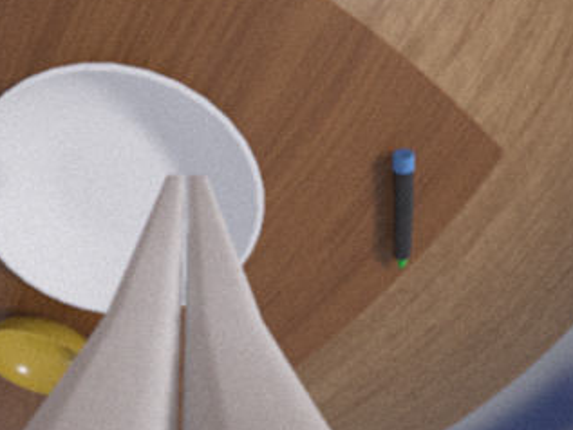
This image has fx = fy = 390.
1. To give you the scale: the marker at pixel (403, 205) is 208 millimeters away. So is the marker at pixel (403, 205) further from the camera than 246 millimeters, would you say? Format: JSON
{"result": false}
